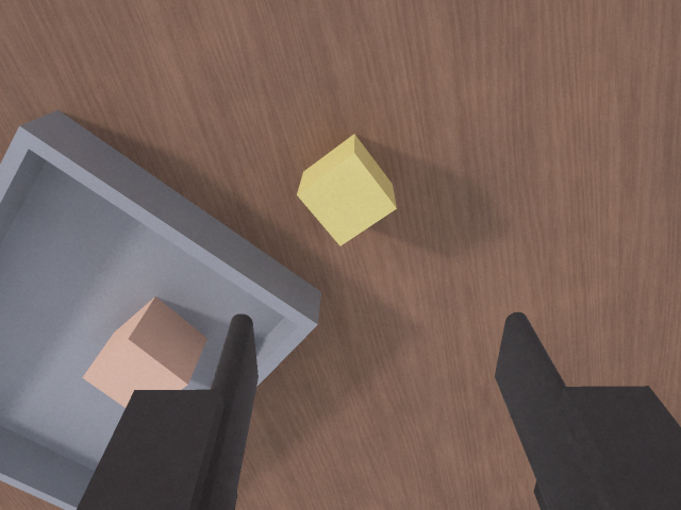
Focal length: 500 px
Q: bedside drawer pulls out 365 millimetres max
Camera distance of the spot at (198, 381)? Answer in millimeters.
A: 298 millimetres
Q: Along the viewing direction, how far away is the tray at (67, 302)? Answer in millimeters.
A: 273 millimetres
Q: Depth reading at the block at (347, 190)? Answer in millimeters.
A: 210 millimetres
